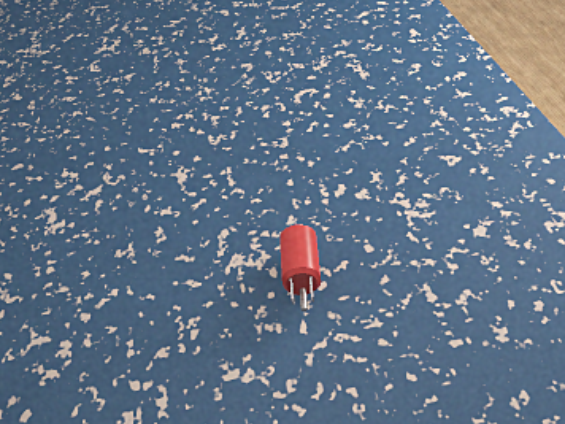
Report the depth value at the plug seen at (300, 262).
~34.9 cm.
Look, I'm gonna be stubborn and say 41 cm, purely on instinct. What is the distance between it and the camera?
~34.9 cm.
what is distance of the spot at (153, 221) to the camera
~43.4 cm.
